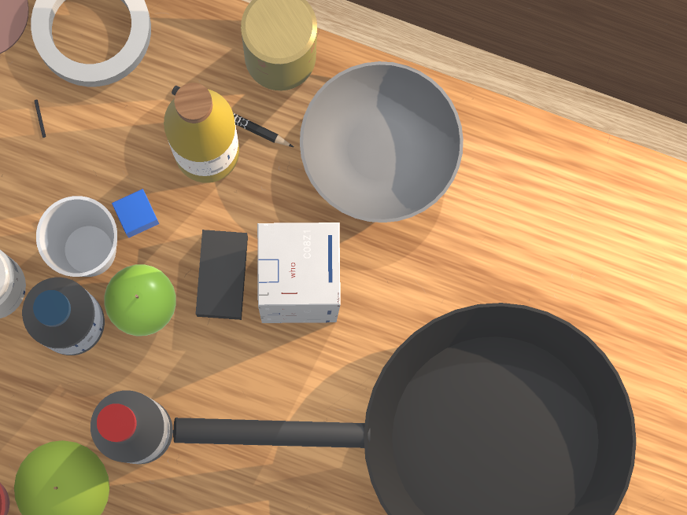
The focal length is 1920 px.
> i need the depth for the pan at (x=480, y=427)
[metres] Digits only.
1.74
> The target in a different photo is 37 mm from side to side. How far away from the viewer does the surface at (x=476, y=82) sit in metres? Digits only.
2.7
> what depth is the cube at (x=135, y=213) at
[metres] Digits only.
1.73
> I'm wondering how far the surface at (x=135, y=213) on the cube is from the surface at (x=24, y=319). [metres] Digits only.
0.15
